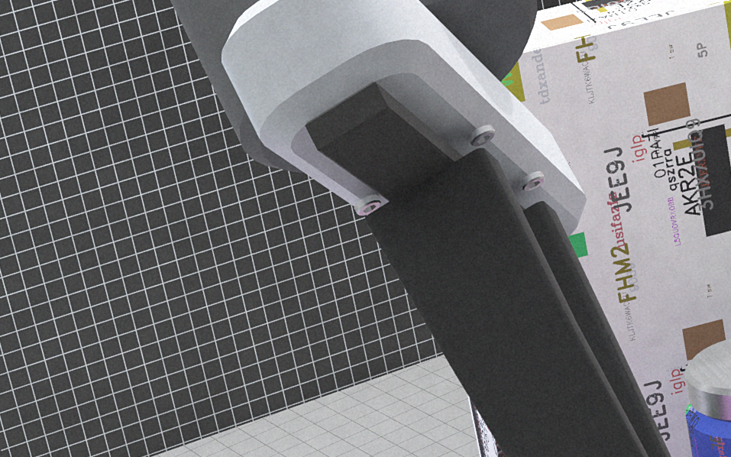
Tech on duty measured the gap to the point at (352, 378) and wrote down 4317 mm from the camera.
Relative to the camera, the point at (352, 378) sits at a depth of 4317 mm.
